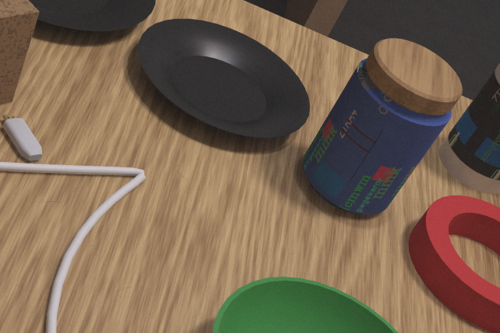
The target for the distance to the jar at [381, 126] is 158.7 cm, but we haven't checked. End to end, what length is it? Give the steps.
Depth ≈ 65.3 cm
Edges: (329, 203), (431, 51)
Apparent size = sqrt((431 - 329)^2 + (203 - 51)^2) = 183 px
Focal length ≈ 940 px
Physical size = depth * apparent size / focal length = 65.3 * 183 / 940 = 12.7 cm
